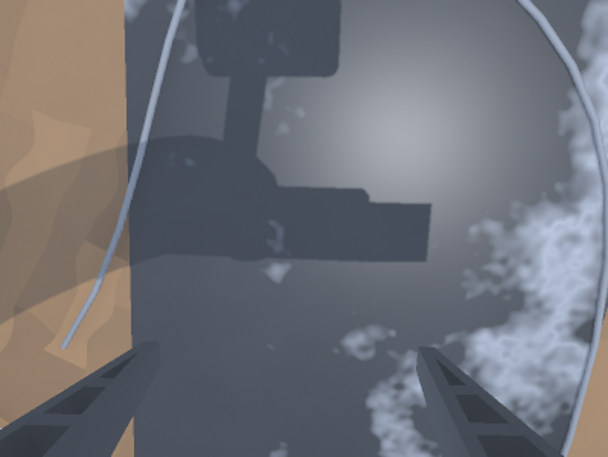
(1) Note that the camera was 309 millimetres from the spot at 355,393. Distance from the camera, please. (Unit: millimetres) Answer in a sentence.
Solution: The depth is 309 millimetres.
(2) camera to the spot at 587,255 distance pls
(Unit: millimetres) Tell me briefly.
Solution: 260 millimetres from the camera.
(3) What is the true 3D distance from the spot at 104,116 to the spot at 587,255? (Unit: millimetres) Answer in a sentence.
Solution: It comes to 321 millimetres.
